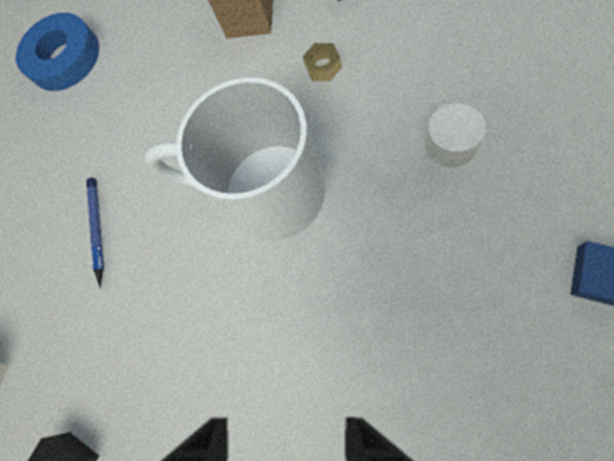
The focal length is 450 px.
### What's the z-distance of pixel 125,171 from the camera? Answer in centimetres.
35.1 centimetres

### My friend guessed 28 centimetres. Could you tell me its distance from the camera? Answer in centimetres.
35.1 centimetres

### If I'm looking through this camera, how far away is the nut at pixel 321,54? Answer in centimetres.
34.5 centimetres

